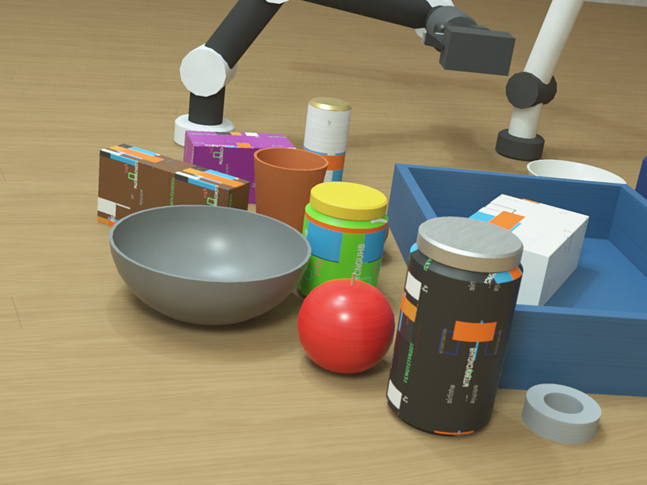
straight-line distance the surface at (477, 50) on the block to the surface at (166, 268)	56.9 cm
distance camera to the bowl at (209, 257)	93.6 cm
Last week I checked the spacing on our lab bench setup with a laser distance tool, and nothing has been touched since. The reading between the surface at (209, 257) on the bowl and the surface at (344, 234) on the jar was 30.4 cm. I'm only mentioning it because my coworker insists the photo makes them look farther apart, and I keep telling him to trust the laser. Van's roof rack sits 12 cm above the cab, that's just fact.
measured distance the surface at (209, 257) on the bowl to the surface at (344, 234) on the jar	30.4 cm
